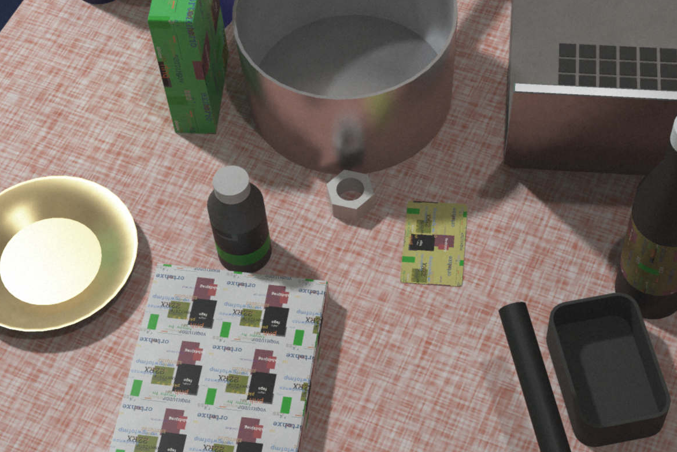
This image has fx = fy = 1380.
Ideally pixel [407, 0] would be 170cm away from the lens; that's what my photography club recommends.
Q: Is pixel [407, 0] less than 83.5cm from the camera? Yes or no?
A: no
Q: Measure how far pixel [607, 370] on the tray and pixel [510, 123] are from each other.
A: 22cm
